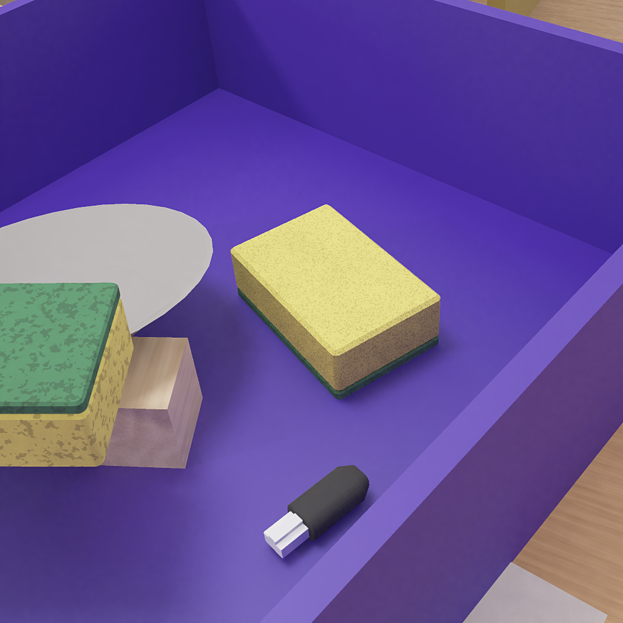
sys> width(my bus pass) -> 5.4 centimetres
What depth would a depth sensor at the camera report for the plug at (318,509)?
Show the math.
True size ≈ 1.8 cm
Edge pixels: (303, 493), (331, 527)
Size in the image = sqrt((331 - 303)^2 + (527 - 493)^2) = 44 px
Focal length ≈ 840 px
Distance = focal length * true size / size in the image = 840 * 1.8 / 44 = 34.4 cm
